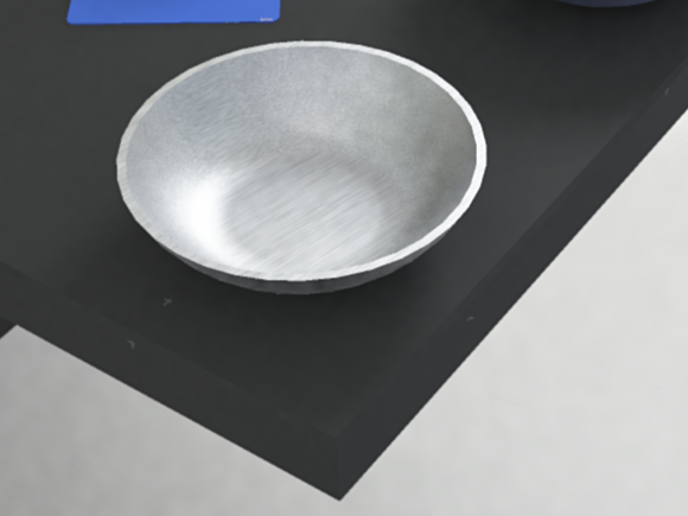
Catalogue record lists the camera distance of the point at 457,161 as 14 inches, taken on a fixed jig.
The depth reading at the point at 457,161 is 14 inches.
